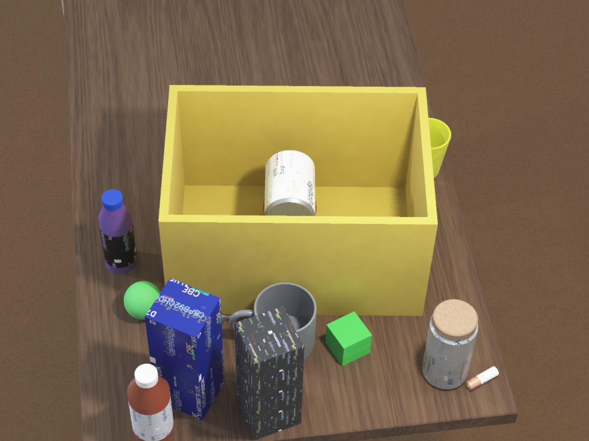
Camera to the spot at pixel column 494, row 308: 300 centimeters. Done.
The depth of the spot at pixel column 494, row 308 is 300 centimeters.
